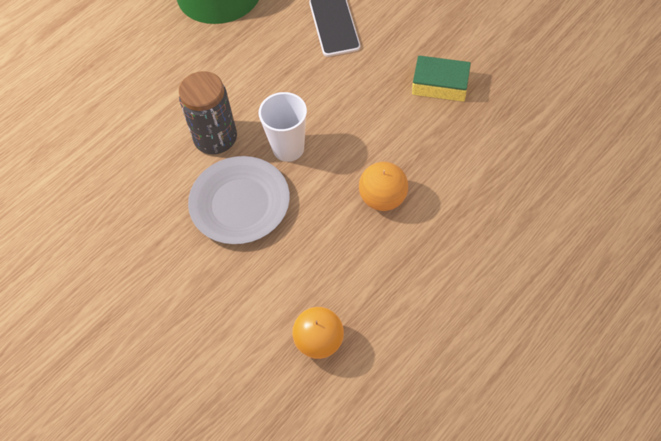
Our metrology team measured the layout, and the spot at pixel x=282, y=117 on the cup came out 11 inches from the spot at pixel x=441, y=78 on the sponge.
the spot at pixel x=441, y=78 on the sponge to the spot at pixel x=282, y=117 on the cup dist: 11 inches.
